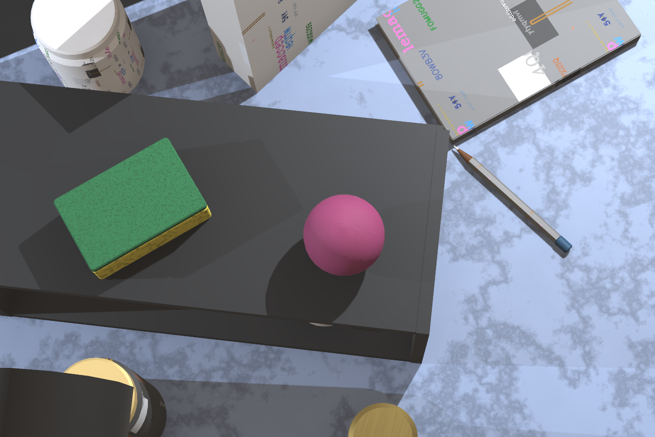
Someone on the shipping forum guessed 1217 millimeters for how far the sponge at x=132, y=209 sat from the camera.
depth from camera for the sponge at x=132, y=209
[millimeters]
921

